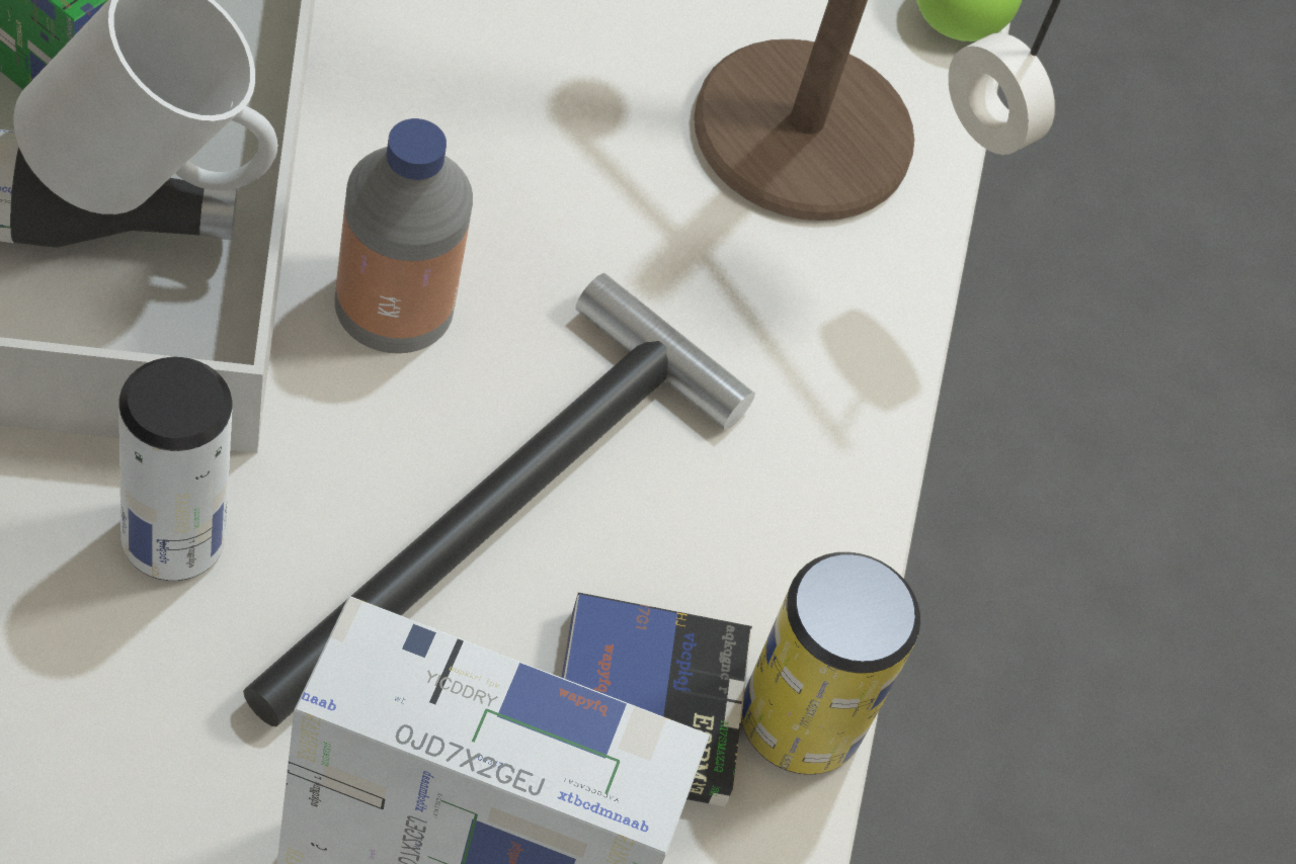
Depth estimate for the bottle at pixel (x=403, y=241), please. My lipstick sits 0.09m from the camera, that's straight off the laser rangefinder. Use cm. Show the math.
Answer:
Actual span: about 6.5 cm
Edge pixels: (342, 228), (465, 242)
Apparent span = sqrt((465 - 342)^2 + (242 - 228)^2) = 124 px
Focal length: about 2520 px
Distance = focal length * actual span / apparent span = 2520 * 6.5 / 124 = 132.1 cm
